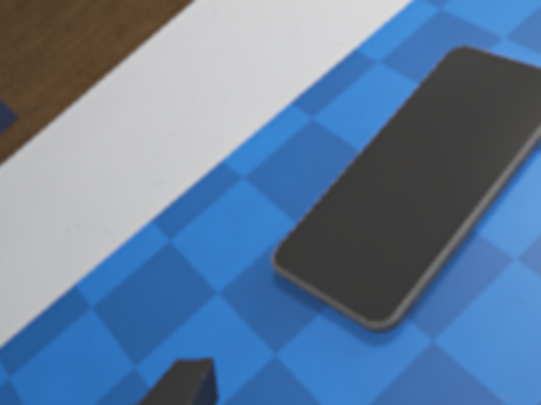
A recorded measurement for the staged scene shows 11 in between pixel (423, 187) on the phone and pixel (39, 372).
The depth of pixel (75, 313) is 20 in.
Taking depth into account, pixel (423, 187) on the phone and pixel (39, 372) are 11 in apart.
